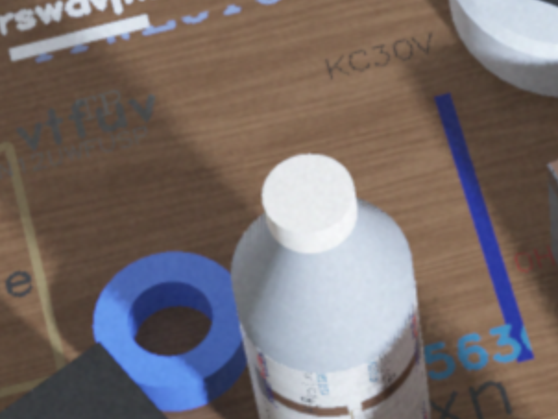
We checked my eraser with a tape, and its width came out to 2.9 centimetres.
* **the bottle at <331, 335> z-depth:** 119.3 centimetres
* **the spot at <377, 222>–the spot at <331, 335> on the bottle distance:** 4.2 centimetres
